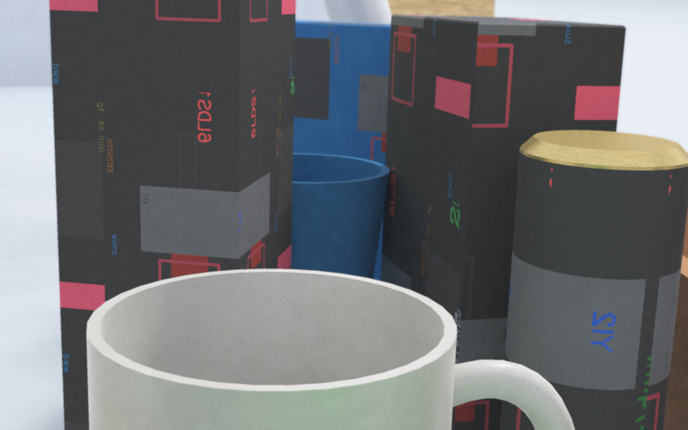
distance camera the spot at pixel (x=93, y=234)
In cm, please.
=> 32.3 cm.
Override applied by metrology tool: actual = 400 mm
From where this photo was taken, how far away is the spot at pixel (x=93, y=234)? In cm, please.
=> 40 cm.
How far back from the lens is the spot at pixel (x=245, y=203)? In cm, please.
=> 39.5 cm.
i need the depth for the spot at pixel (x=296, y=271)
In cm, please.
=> 34.5 cm.
